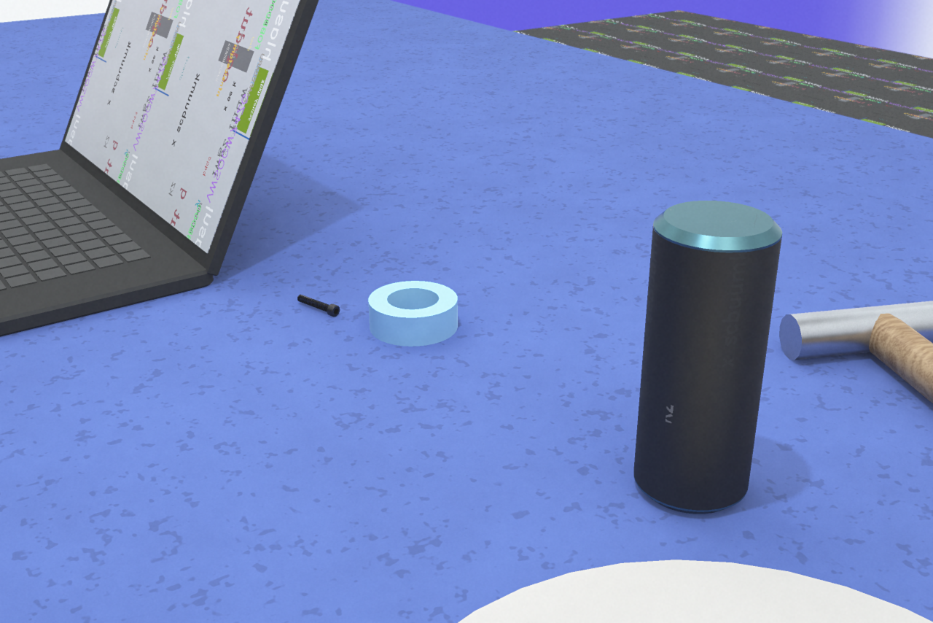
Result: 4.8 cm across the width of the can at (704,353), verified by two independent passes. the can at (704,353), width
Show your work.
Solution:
Actual span ≈ 4.8 cm (as stated)
There's nothing to calculate: the width is 4.8 cm.
